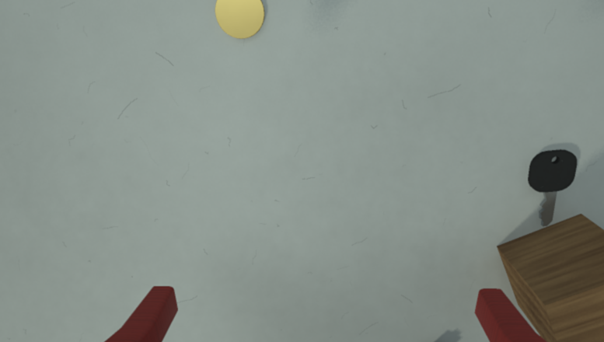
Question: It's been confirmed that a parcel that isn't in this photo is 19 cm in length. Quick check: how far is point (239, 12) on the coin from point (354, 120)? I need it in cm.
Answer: 7.1

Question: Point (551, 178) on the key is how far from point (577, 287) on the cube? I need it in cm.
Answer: 5.4

